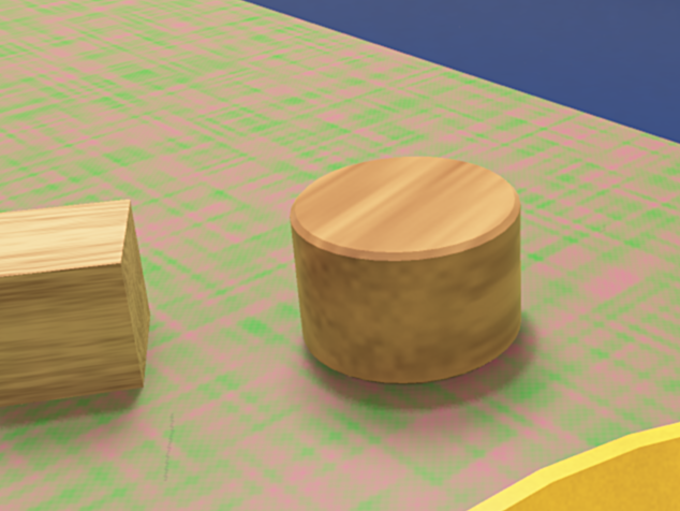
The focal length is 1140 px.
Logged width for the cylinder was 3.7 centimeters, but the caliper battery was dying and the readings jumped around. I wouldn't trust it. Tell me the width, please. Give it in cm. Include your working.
Depth ≈ 25.1 cm
Edge pixels: (296, 270), (520, 270)
Apparent span = 520 - 296 = 224 px
Actual span = depth * apparent span / focal length = 25.1 * 224 / 1140 = 4.9 cm
